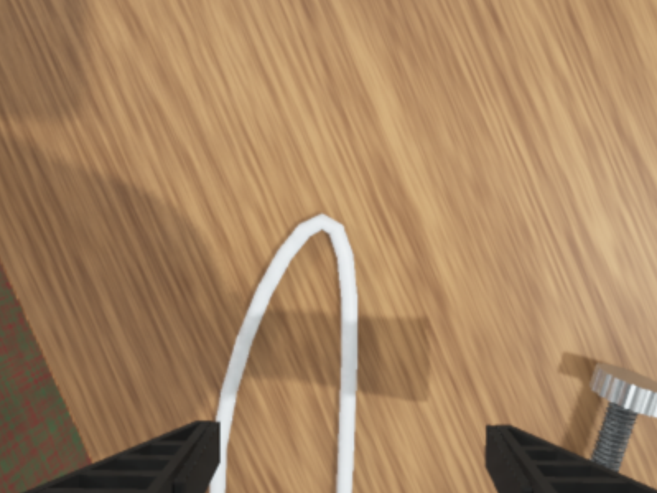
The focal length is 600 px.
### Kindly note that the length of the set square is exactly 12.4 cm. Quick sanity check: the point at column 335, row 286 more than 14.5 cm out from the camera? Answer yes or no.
Yes.

